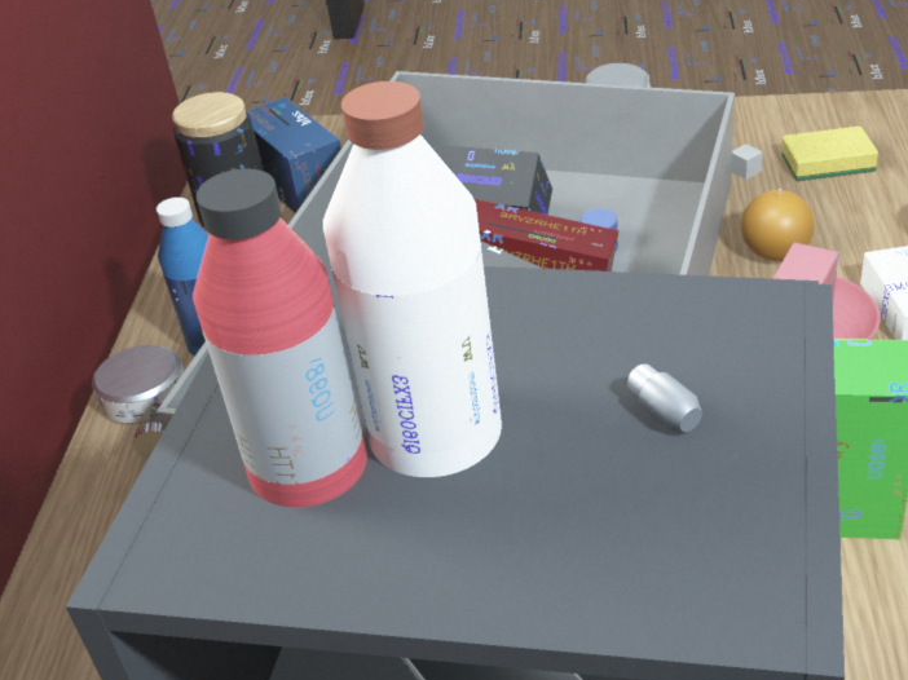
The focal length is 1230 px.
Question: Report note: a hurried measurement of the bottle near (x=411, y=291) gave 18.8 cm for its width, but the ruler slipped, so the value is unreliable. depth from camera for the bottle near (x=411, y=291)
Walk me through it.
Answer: Actual span ~ 6.0 cm
Edge pixels: (337, 293), (482, 264)
Span in pixels = sqrt((482 - 337)**2 + (293 - 264)**2) = 148 px
Distance = focal length * actual span / span in pixels = 1230 * 6.0 / 148 = 49.9 cm
